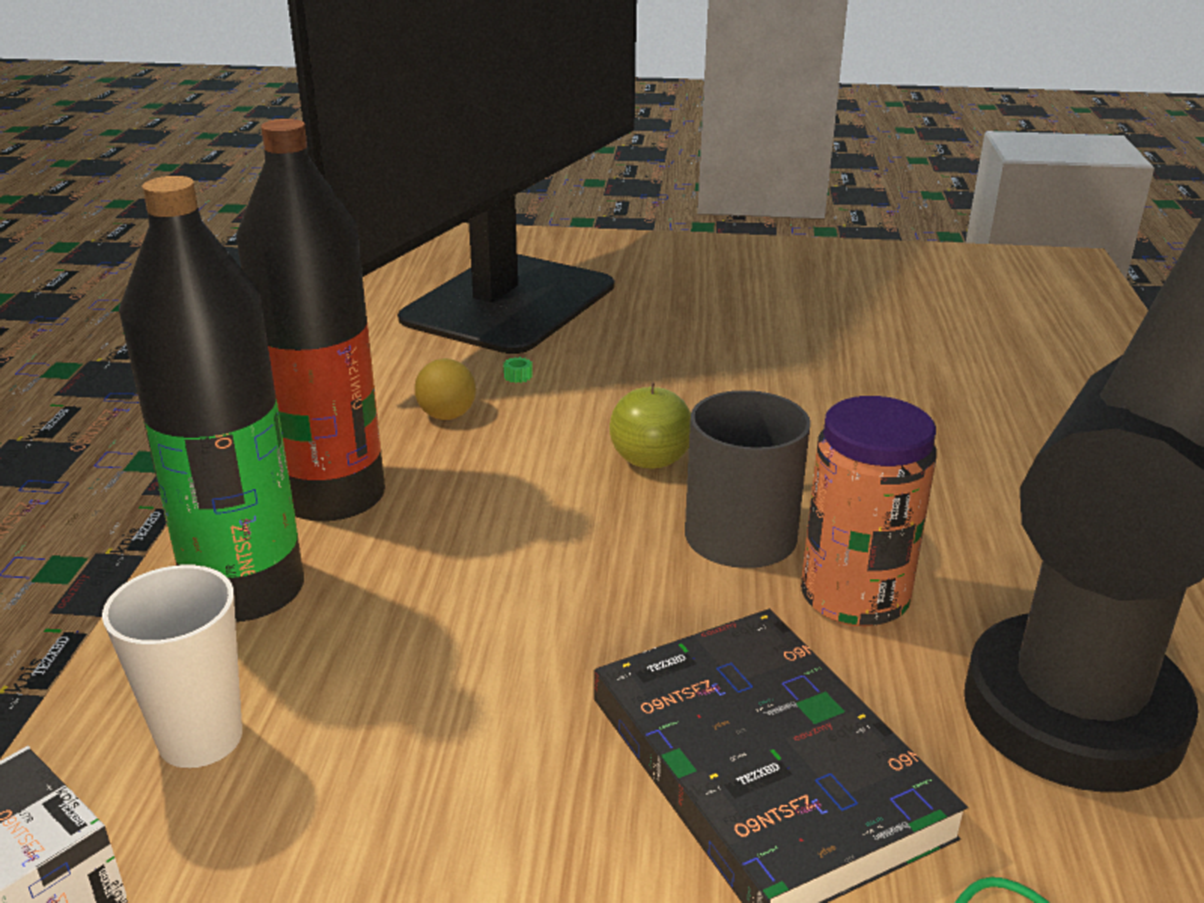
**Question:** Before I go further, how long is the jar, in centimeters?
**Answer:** About 16.5 cm.

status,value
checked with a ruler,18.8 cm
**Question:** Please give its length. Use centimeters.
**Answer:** 18.8 cm.

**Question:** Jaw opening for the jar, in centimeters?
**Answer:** About 8.9 cm.

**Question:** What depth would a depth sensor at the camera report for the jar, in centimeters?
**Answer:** About 90.9 cm.

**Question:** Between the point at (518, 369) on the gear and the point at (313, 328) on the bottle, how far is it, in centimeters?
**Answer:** About 36 cm.

